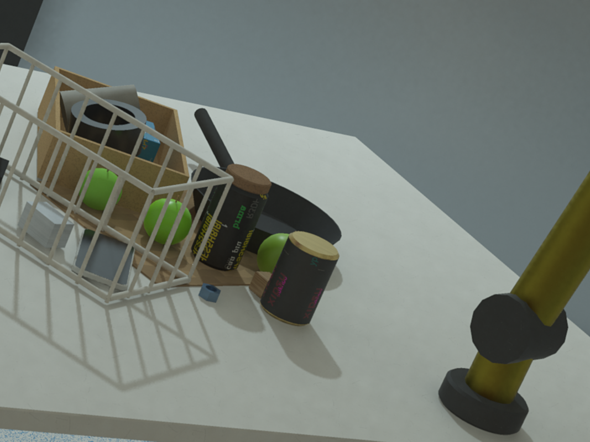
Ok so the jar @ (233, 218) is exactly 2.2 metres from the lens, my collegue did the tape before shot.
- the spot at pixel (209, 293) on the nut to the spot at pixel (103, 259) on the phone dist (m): 0.1
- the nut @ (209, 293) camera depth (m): 2.1
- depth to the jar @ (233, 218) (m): 2.2
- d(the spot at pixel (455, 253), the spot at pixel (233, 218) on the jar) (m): 0.5
